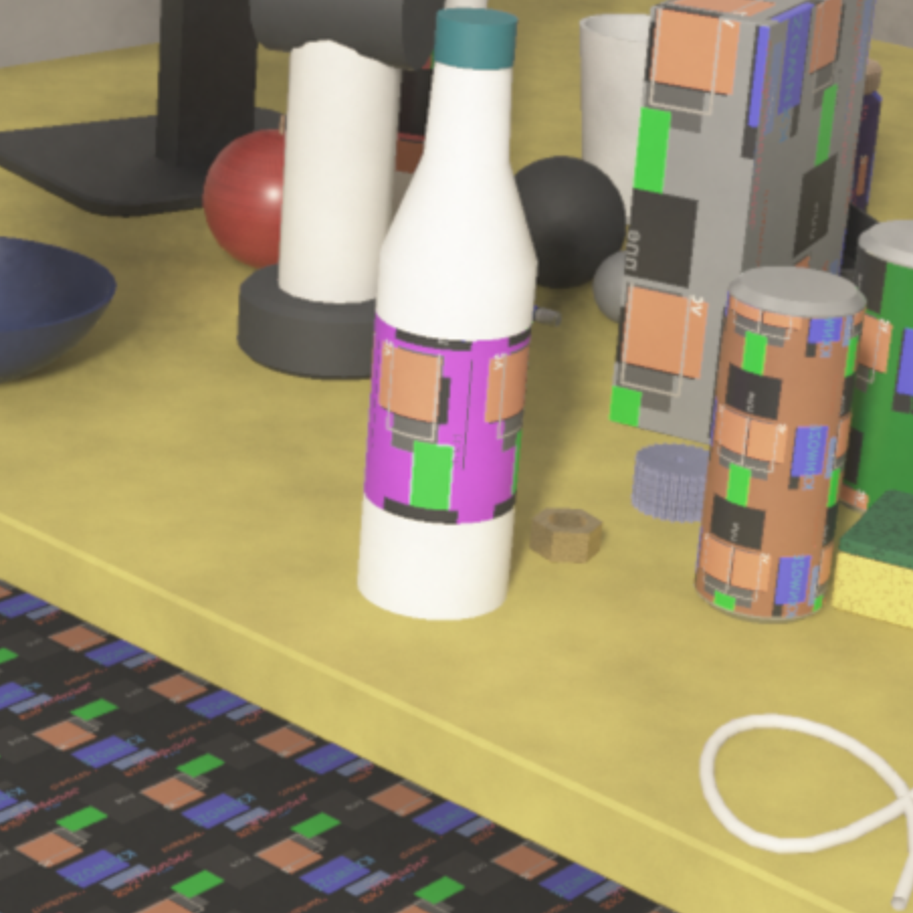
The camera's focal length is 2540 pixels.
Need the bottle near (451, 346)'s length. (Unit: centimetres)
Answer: Around 23 centimeters
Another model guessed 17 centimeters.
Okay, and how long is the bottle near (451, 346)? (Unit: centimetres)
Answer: Around 23 centimeters
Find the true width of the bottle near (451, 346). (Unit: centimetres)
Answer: Around 6 centimeters
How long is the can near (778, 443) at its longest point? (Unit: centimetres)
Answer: Around 14 centimeters
